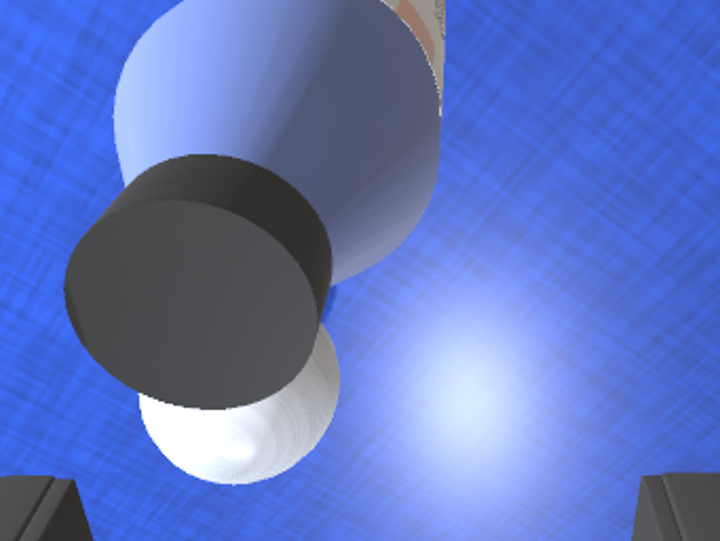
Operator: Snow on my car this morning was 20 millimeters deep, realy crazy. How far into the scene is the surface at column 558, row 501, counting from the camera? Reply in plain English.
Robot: The distance between the lens and the surface at column 558, row 501 is 337 millimeters.
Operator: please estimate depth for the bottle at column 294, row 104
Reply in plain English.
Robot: Seen from the camera, the bottle at column 294, row 104 lies at a depth of 110 millimeters.
